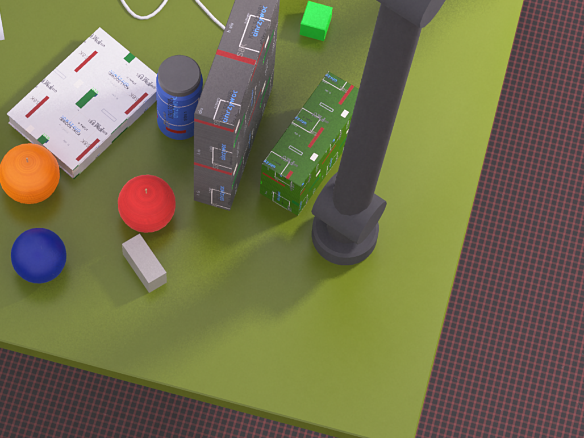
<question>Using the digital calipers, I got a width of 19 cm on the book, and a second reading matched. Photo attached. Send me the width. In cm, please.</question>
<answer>19 cm</answer>
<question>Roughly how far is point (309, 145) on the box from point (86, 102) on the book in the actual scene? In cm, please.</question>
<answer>Straight line: 33 cm.</answer>
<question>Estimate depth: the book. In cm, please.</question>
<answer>The depth is 300 cm.</answer>
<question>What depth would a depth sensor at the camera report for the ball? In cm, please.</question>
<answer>That's 286 cm.</answer>
